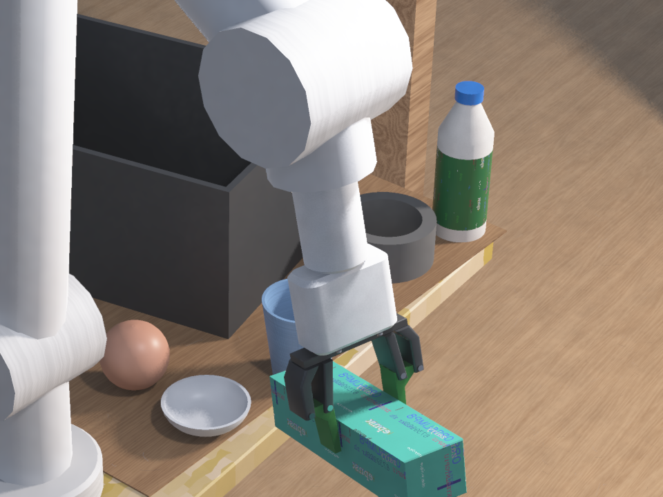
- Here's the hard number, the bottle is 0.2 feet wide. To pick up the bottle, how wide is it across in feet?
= 0.2
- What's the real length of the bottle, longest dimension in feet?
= 0.6
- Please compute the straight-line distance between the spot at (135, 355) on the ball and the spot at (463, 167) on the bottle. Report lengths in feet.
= 1.5
